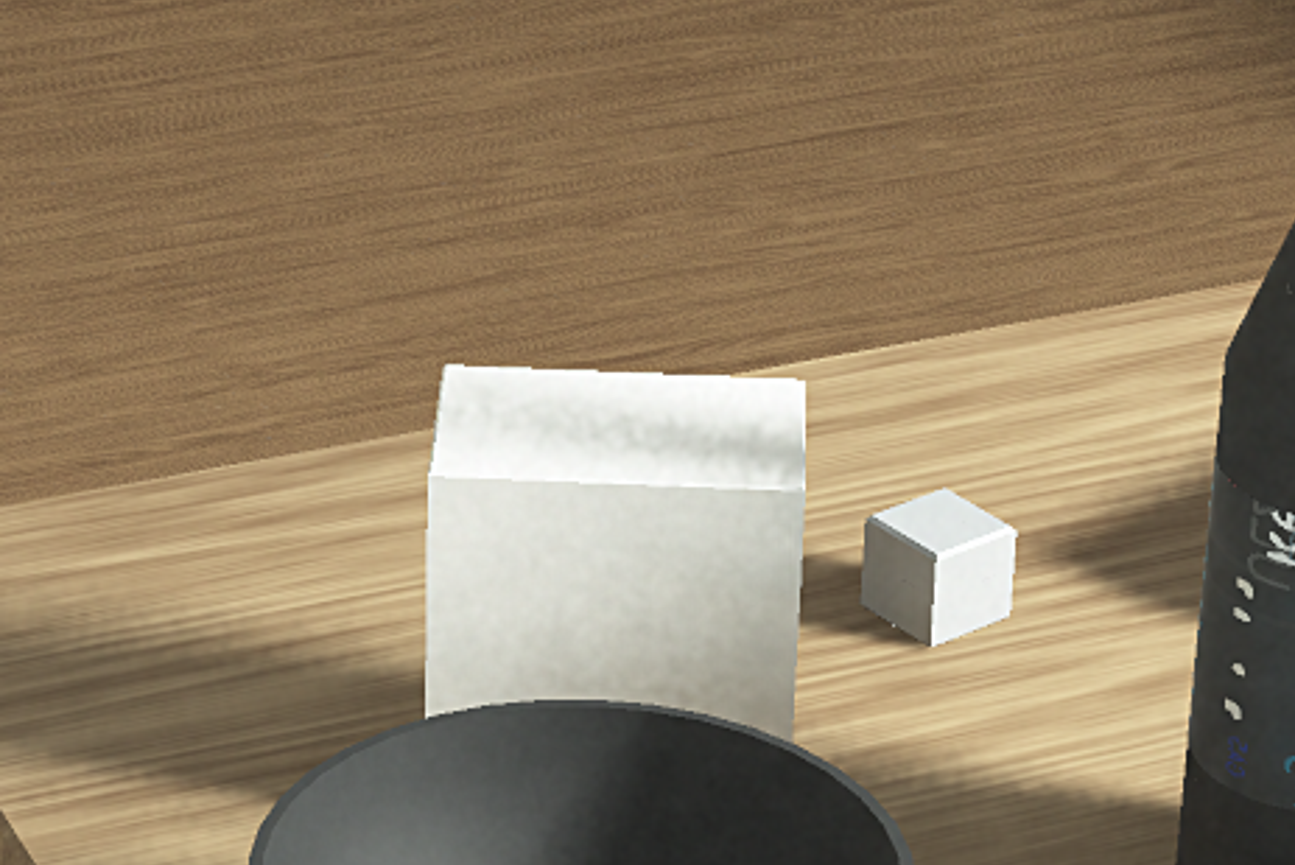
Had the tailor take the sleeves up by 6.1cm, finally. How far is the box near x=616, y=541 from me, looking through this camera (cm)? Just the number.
116
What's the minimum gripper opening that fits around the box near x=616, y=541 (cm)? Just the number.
9
